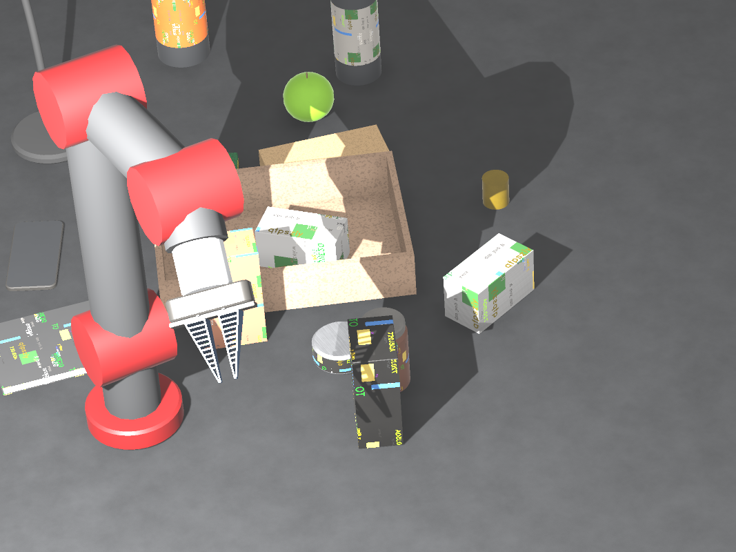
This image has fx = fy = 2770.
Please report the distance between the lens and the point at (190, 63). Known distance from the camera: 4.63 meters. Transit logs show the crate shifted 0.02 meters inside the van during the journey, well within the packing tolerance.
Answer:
4.63 meters
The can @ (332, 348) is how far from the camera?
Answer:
4.01 meters
